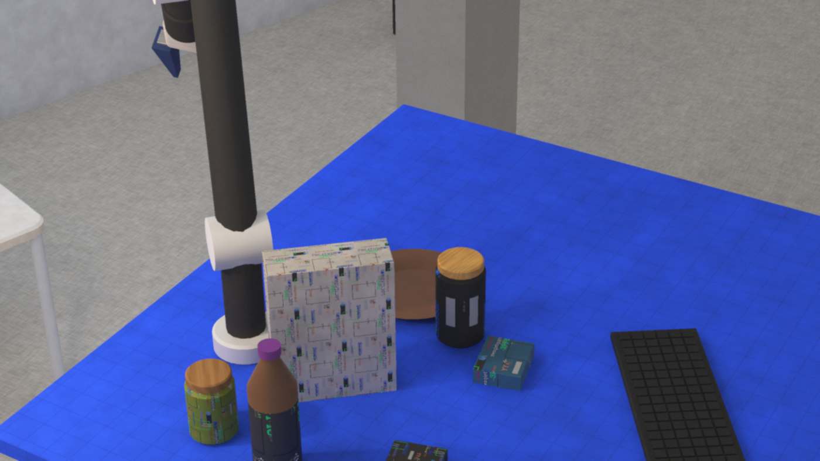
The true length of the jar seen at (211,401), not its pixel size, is 12 cm.
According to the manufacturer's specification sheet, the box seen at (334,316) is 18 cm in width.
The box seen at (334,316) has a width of 18 cm.
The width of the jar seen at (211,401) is 7 cm.
